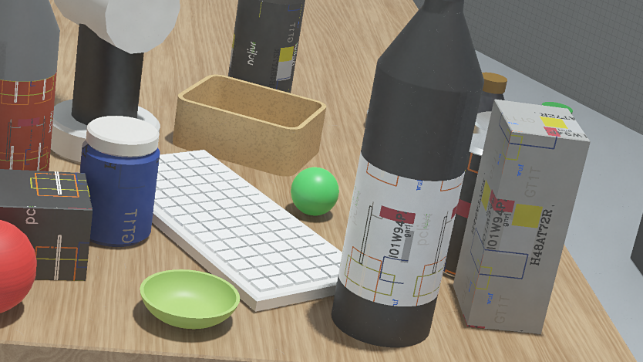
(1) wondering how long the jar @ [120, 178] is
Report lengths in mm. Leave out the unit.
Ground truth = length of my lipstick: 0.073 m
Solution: 118
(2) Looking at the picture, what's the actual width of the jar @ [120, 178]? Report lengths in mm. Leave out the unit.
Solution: 62
